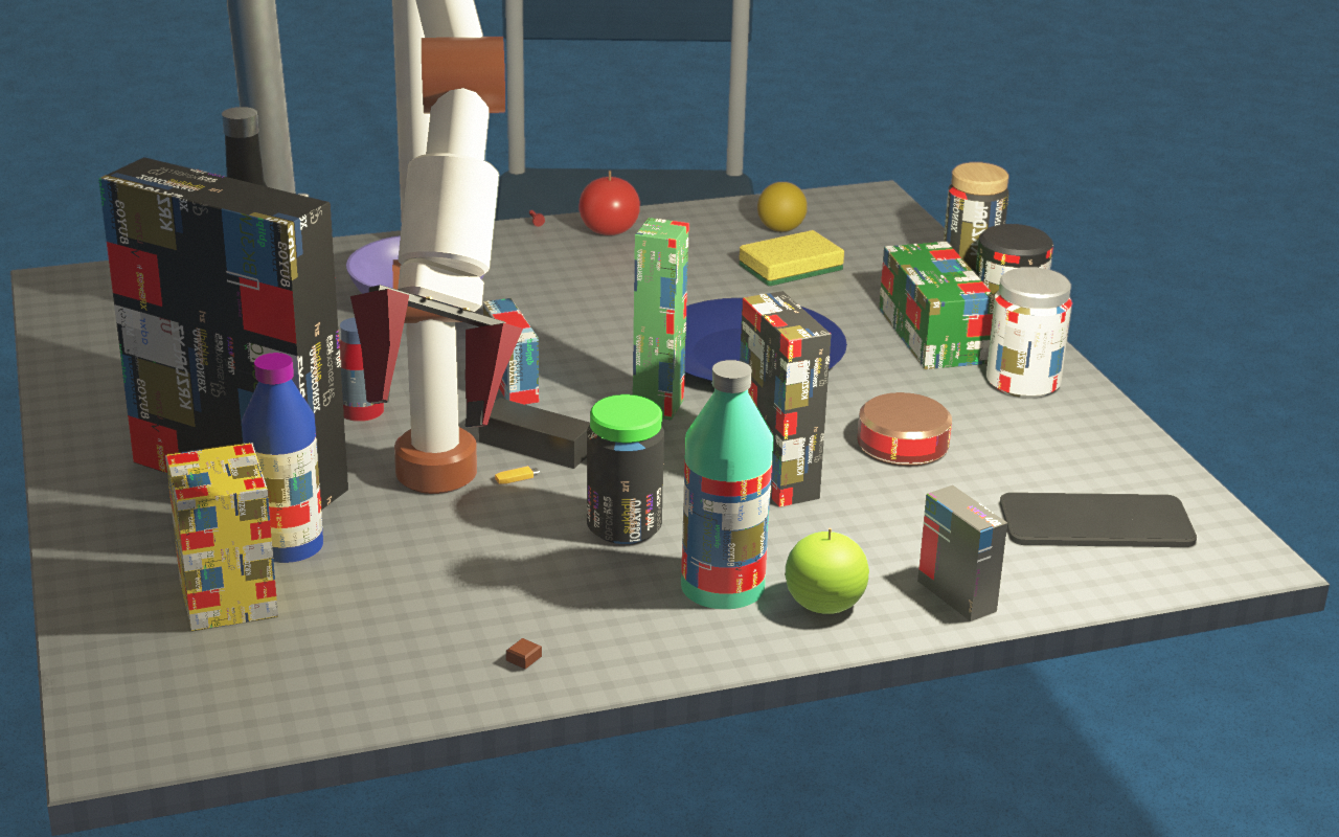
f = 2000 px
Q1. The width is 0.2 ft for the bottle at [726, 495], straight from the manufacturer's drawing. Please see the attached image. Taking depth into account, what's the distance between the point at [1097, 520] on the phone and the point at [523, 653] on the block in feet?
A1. 1.6

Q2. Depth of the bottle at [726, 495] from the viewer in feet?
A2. 4.6

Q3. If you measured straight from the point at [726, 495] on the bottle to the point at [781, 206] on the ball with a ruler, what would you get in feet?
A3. 2.2

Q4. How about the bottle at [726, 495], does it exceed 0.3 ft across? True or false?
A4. false

